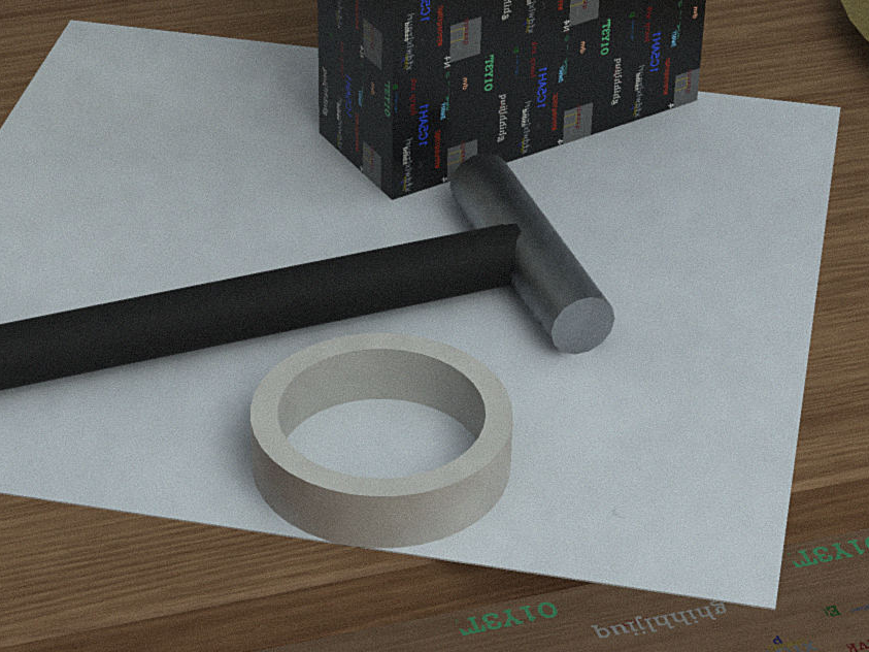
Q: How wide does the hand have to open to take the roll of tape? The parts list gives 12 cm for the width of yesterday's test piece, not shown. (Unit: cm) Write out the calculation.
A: Distance ~ 90.5 cm
Opposite edges: (252, 441), (511, 441)
Apparent span = 511 - 252 = 259 px
Focal length ~ 2520 px
True span = distance * apparent span / focal length = 90.5 * 259 / 2520 = 9.3 cm
